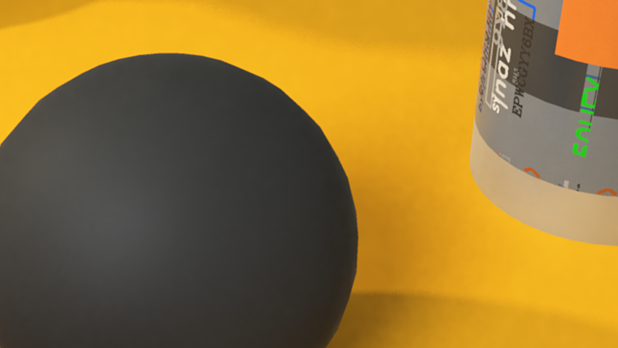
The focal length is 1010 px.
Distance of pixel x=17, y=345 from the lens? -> 17.3 cm.
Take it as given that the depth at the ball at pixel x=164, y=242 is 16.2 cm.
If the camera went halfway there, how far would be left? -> 8.1 cm.
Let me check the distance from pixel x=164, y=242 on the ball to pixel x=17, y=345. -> 3.5 cm.
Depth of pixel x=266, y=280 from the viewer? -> 16.8 cm.
